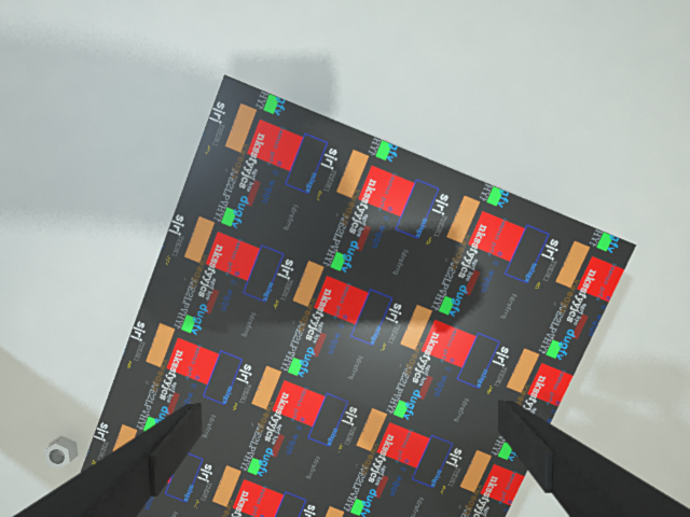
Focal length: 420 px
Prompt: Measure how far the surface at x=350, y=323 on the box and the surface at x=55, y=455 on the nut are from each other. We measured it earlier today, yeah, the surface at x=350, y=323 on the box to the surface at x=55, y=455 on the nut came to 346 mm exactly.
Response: 346 mm

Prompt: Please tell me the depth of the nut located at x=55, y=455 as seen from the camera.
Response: around 406 mm

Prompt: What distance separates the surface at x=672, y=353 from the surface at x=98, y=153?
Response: around 563 mm

